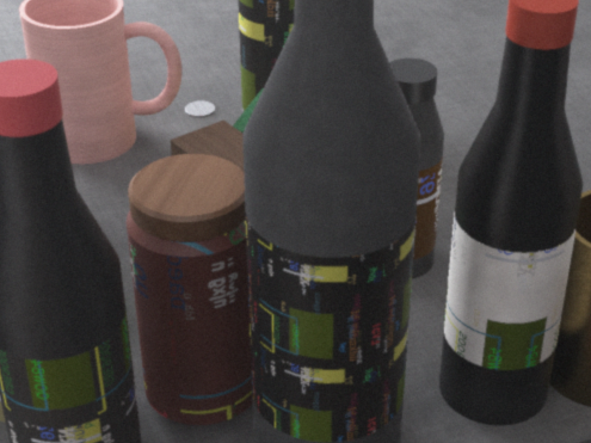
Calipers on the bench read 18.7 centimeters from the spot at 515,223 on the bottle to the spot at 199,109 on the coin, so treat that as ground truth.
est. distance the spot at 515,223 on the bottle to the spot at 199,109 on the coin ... 18.7 centimeters
